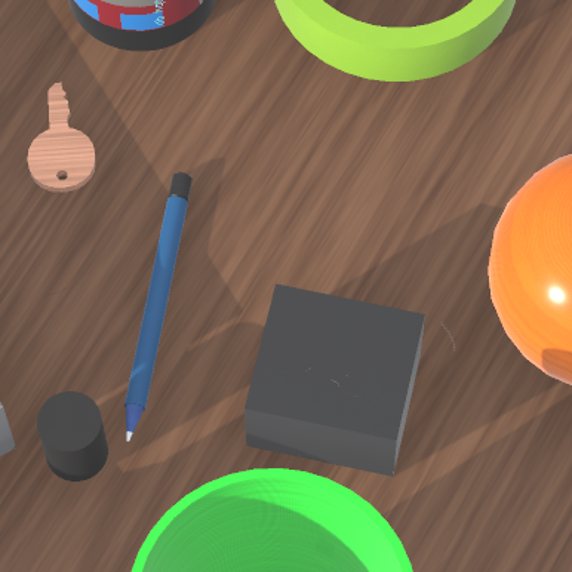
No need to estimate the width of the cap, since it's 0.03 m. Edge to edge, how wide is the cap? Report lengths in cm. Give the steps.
Physical span ≈ 3.0 cm (your figure)
There's nothing to calculate: the width is 3.0 cm.
